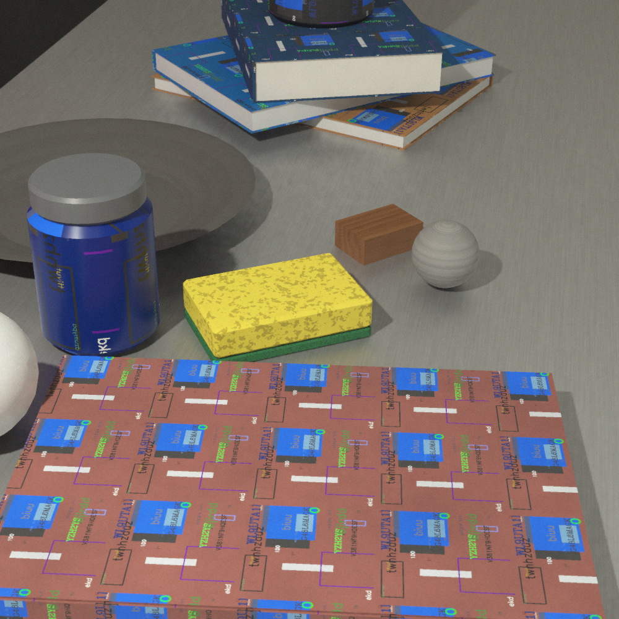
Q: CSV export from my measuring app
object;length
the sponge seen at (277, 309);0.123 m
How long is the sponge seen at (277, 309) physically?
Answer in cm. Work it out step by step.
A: True size: about 12.3 cm (your figure)
There's nothing to calculate: the length is 12.3 cm.
